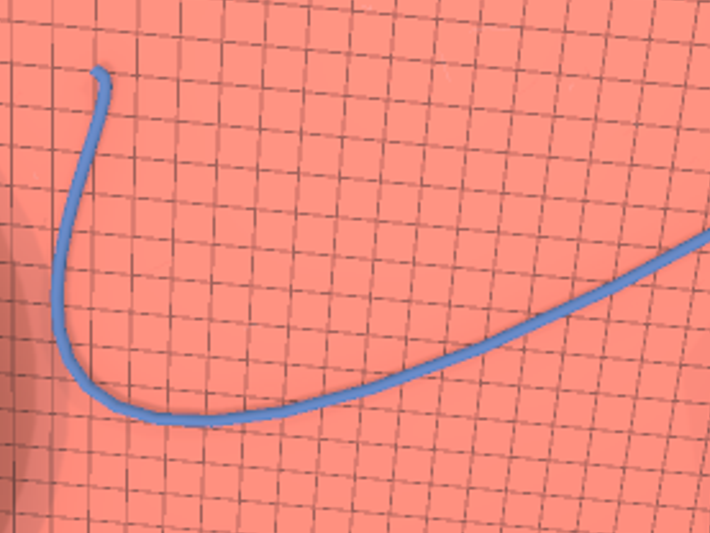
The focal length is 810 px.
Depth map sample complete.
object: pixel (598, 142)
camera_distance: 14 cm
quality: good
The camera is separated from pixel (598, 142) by 14 cm.
